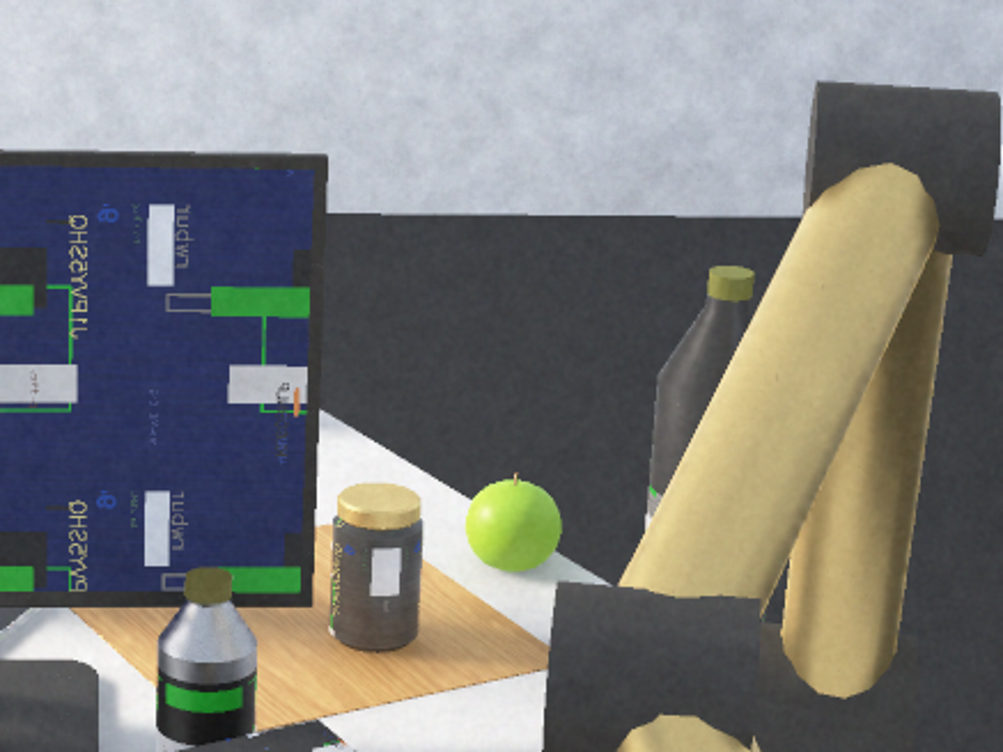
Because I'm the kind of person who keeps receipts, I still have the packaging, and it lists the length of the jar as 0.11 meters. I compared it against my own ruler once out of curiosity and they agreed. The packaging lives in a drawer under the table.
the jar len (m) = 0.11
